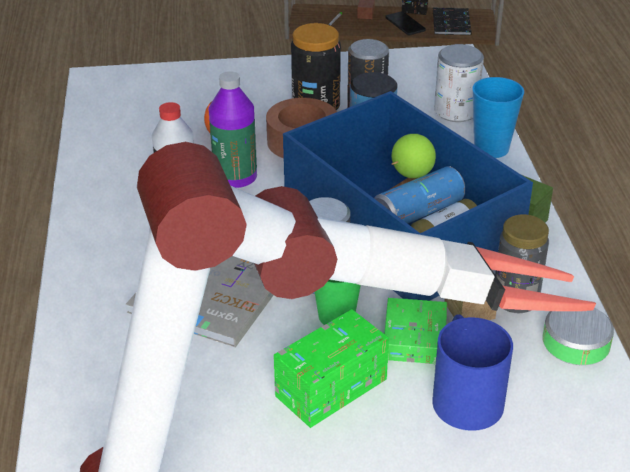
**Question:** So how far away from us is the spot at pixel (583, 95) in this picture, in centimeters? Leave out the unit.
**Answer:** 317.8

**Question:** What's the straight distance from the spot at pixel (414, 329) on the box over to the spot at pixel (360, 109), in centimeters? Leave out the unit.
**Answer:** 40.2

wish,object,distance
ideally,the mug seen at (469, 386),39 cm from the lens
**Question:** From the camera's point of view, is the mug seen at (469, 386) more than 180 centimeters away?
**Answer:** No.

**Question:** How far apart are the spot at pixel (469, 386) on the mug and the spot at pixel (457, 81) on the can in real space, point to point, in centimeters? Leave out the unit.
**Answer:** 67.3

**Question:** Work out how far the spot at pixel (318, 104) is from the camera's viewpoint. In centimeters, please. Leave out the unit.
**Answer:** 172.6

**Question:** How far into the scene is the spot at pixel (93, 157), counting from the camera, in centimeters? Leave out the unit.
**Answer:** 169.3

